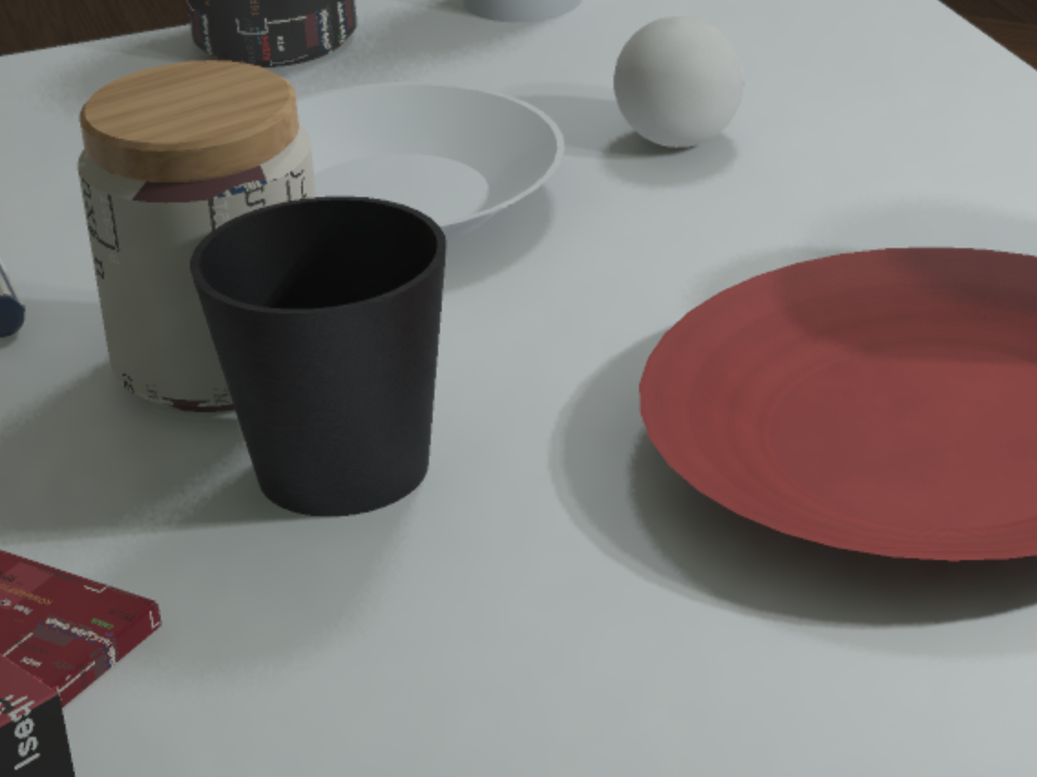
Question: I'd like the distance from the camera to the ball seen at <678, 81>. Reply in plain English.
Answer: The depth is 102.9 centimetres.

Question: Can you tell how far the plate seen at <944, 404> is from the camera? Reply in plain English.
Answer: 86.4 centimetres.

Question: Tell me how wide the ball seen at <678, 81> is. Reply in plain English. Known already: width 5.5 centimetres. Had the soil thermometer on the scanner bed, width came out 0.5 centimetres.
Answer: 5.5 centimetres, going by the figure you gave.

